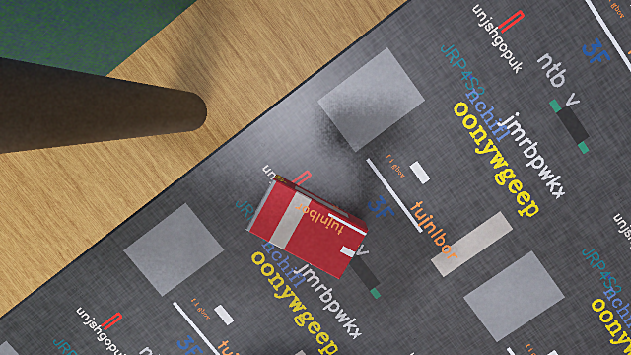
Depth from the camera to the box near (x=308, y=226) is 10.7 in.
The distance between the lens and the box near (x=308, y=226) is 10.7 in.
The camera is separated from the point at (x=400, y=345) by 12.1 in.
